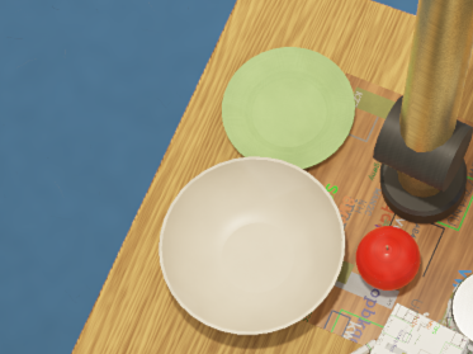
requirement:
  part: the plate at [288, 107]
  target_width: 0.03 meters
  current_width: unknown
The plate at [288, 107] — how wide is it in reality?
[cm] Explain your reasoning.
Distance from the camera ~ 148.9 cm
Edge pixels: (224, 92), (353, 118)
Span in the image = sqrt((353 - 224)**2 + (118 - 92)**2) = 132 px
Focal length ~ 1360 px
Physical span = distance from the camera * span in the image / focal length = 148.9 * 132 / 1360 = 14.5 cm
